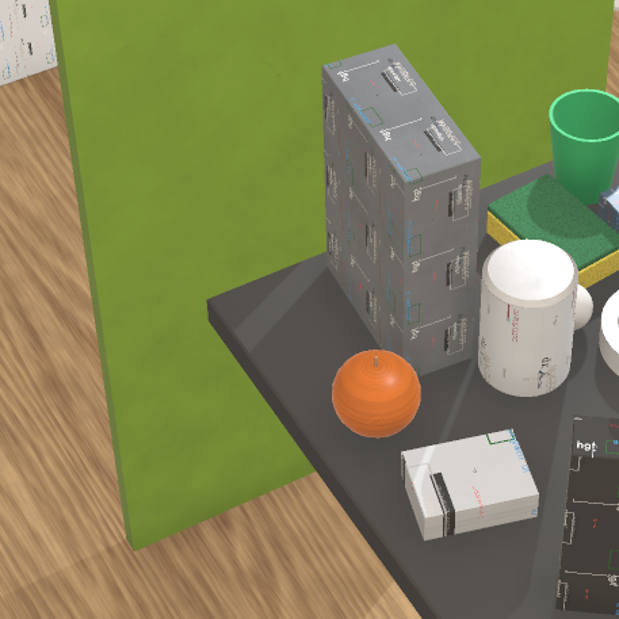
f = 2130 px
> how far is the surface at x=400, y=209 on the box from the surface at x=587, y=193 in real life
about 1 foot
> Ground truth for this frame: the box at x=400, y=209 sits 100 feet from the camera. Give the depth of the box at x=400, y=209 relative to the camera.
It looks closer to 5.2 feet, so I'd double-check that 100 feet.
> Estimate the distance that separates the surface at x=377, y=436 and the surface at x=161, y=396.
about 2 feet
